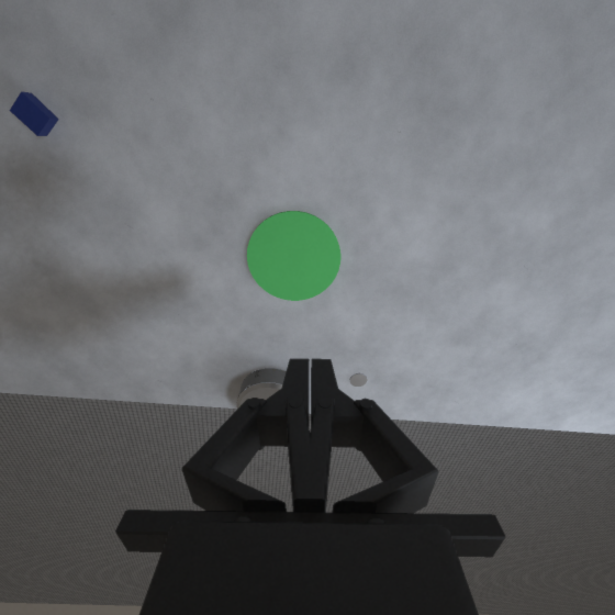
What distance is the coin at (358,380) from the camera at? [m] 0.401 m.
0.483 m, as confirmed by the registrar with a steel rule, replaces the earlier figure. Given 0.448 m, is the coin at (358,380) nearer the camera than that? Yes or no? No.
